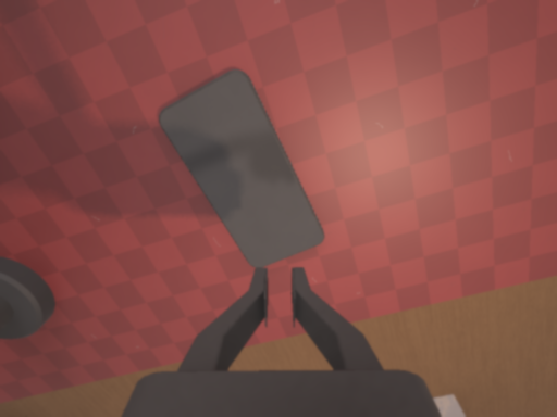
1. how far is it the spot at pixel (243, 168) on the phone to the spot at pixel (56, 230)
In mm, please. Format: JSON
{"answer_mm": 183}
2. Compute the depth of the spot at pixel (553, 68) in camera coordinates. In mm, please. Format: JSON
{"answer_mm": 191}
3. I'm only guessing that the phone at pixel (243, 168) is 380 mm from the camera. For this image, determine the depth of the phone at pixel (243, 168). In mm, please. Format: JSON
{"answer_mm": 215}
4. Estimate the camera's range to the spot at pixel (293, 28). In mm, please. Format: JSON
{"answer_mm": 184}
